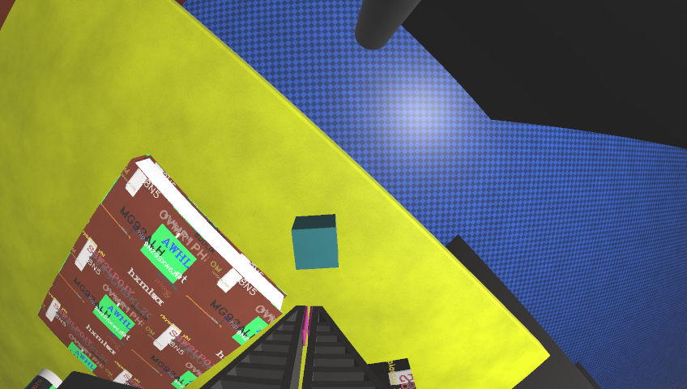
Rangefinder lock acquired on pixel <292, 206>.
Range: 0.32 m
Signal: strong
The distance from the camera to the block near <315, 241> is 0.29 m.
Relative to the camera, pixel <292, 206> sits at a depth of 0.32 m.
